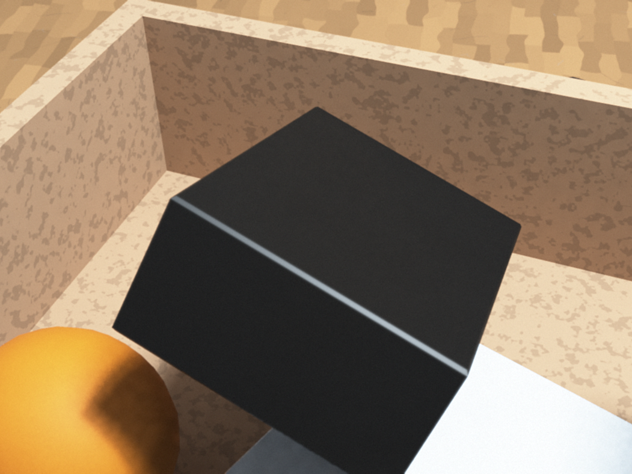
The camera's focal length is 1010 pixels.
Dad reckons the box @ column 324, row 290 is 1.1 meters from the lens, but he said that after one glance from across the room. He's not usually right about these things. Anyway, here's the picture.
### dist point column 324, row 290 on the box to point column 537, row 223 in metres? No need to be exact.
0.18 meters

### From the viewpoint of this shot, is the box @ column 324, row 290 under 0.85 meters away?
yes

